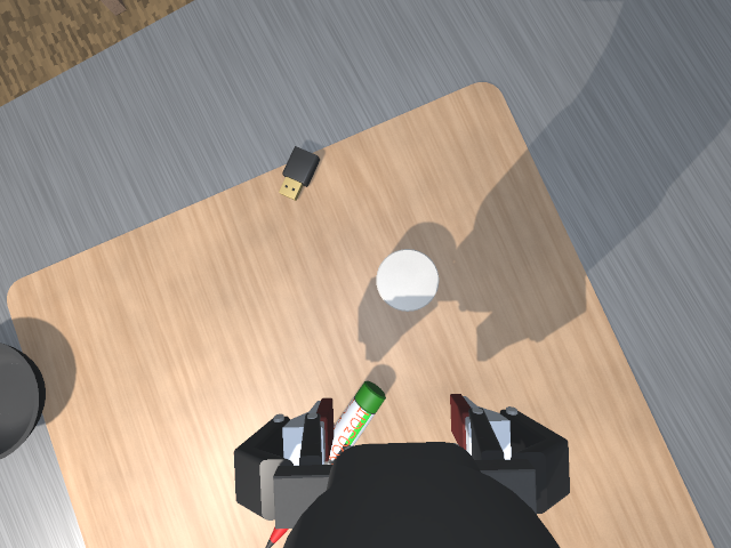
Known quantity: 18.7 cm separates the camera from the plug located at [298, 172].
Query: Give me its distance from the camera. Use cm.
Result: 18.7
